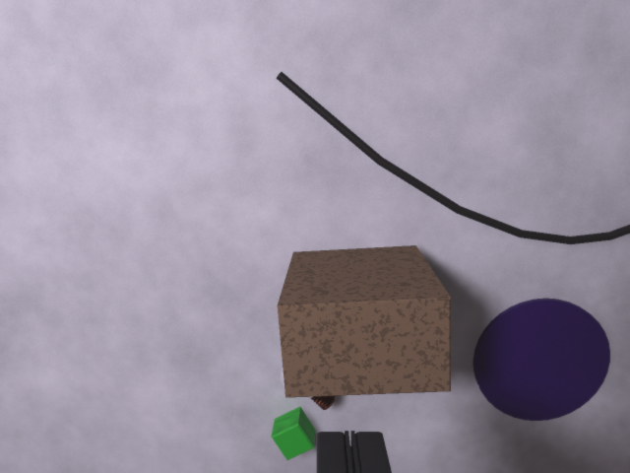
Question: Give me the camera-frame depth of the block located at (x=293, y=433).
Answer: approx. 33.2 cm

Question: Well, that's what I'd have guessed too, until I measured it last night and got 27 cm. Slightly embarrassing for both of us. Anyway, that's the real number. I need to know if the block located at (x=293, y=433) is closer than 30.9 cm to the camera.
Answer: yes

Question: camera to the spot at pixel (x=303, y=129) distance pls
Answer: approx. 24.7 cm

